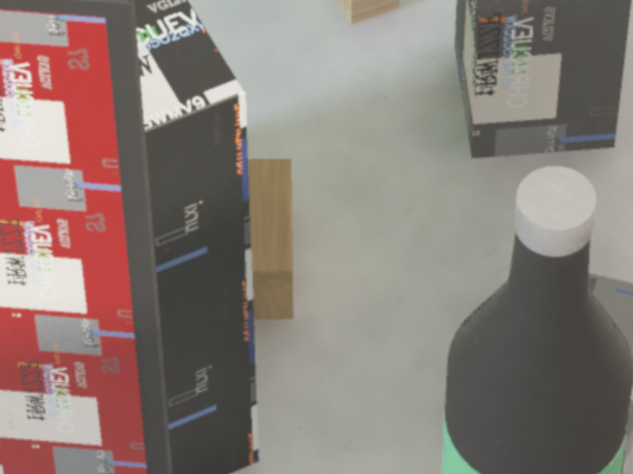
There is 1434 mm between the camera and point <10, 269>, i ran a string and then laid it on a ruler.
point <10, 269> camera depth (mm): 1434
